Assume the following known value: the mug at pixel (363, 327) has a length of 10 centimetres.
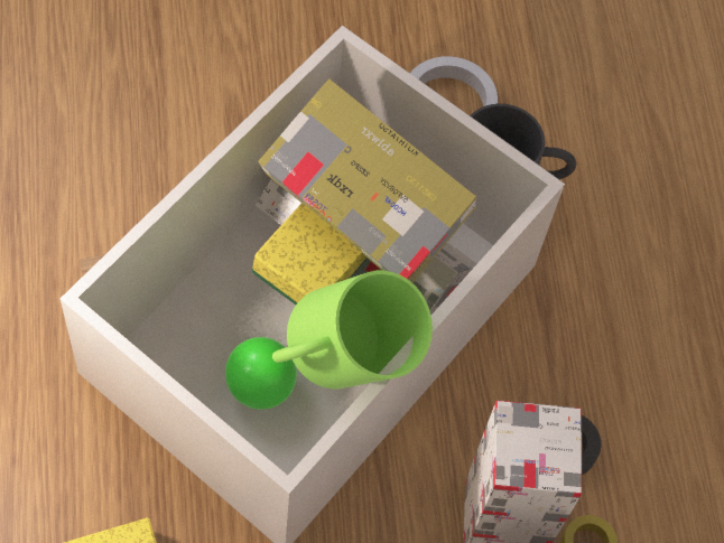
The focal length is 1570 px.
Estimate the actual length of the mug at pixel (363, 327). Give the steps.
True span = 10.0 cm (as stated)
There's nothing to calculate: the length is 10.0 cm.
